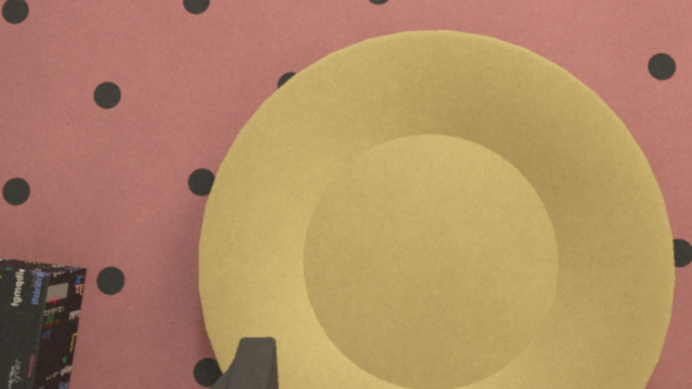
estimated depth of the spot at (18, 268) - 21.2 cm.
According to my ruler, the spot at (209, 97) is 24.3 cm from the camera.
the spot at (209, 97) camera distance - 24.3 cm.
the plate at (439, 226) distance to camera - 23.4 cm.
